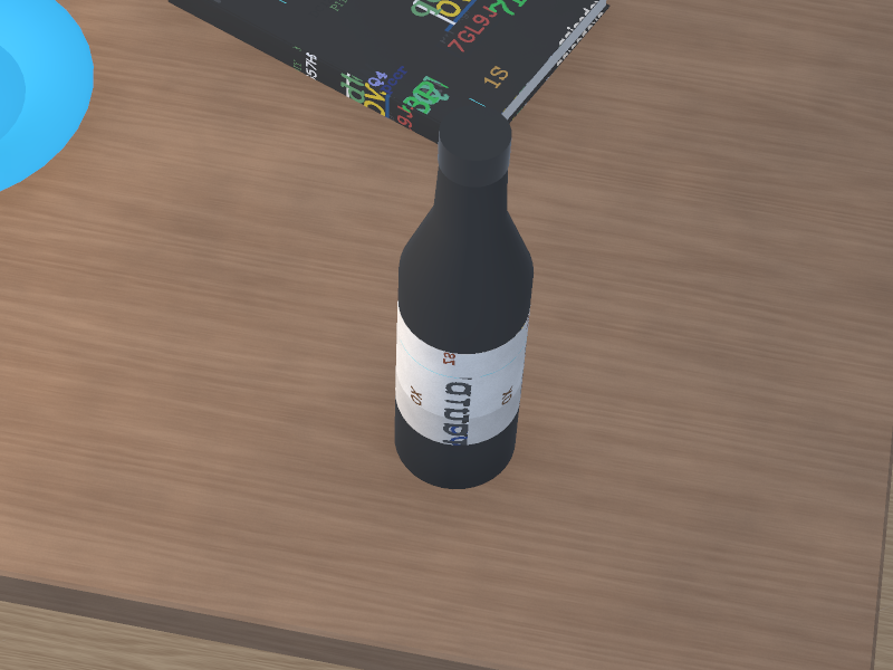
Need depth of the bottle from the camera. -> 976 millimeters
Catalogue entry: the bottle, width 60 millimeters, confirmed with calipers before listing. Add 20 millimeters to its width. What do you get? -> 80 millimeters
